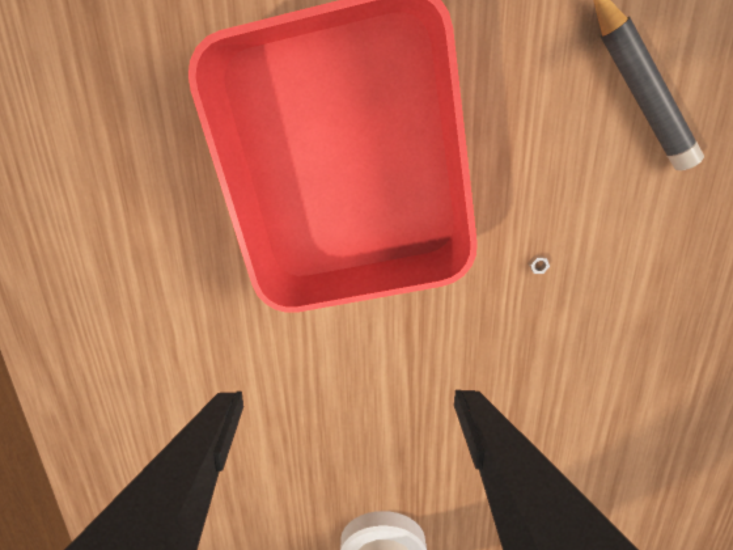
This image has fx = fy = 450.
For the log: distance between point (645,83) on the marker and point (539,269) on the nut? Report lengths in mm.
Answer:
142 millimeters
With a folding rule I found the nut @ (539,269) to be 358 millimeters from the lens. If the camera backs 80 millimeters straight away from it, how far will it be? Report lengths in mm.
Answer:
438 millimeters
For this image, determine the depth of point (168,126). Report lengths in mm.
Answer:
318 millimeters
